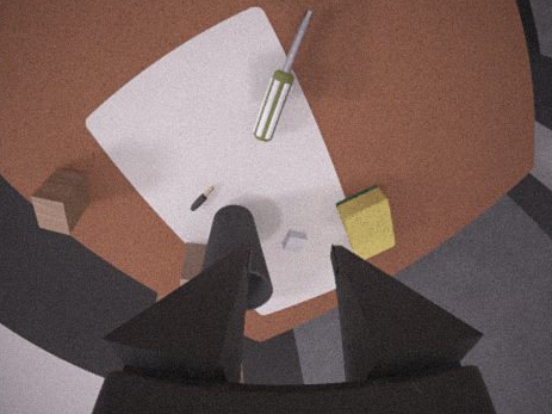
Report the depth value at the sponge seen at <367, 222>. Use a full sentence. Along the camera's viewing axis, the sponge seen at <367, 222> is 12.8 inches out.
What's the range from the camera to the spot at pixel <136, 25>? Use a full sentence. The spot at pixel <136, 25> has a depth from the camera of 7.3 inches.
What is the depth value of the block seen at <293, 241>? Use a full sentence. The range from the camera to the block seen at <293, 241> is 14.1 inches.
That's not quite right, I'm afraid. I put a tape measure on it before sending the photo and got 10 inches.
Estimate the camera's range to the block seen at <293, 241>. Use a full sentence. The block seen at <293, 241> sits 10 inches from the camera.
